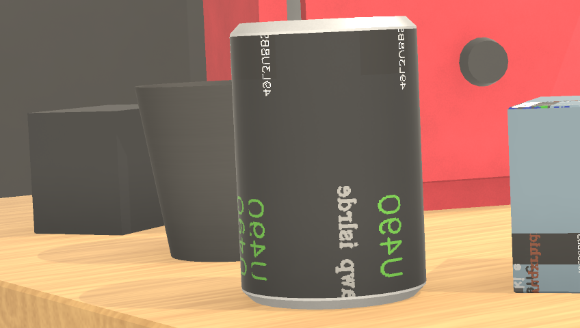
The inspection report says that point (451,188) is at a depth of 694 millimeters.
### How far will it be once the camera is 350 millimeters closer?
344 millimeters.

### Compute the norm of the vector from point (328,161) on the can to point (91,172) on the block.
Roughly 231 millimeters.

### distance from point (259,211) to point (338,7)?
Roughly 229 millimeters.

